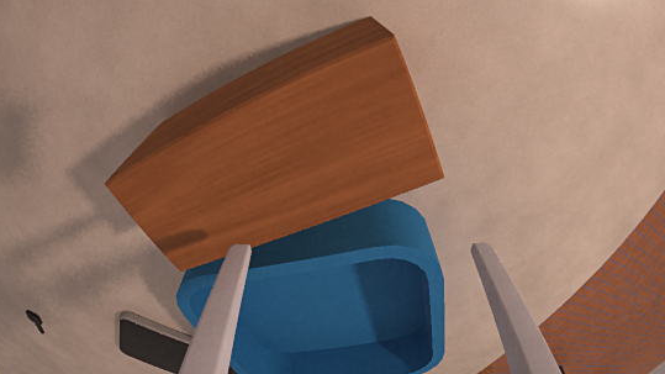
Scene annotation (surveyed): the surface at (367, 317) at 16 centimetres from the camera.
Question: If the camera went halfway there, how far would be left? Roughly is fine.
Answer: 8 centimetres

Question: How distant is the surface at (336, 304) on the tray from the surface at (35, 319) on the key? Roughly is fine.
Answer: ~24 centimetres

